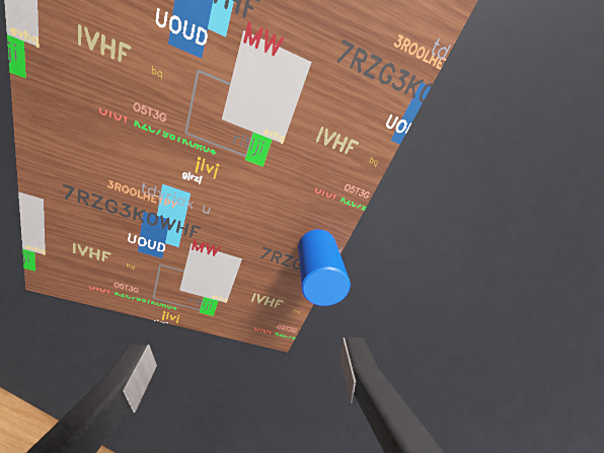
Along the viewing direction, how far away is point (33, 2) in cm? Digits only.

15

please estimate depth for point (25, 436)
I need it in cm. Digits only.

36

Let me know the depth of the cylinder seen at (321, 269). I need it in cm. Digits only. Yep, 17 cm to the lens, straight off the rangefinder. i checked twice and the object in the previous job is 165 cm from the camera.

17

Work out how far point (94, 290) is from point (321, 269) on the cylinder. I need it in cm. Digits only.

21.8

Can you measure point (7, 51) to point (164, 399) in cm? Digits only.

35.9

